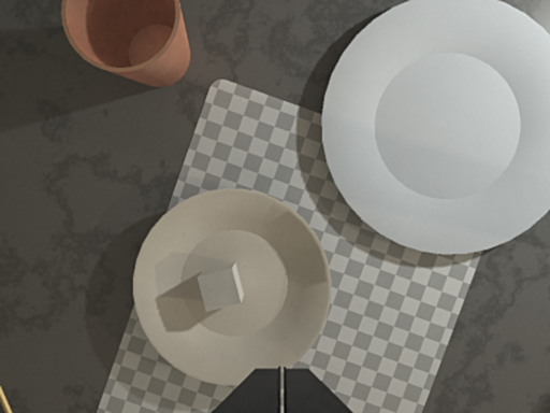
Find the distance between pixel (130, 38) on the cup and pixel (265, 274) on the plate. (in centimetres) 24.7 cm.
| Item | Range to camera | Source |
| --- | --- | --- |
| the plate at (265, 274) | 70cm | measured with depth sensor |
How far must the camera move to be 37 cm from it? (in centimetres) 33 cm.
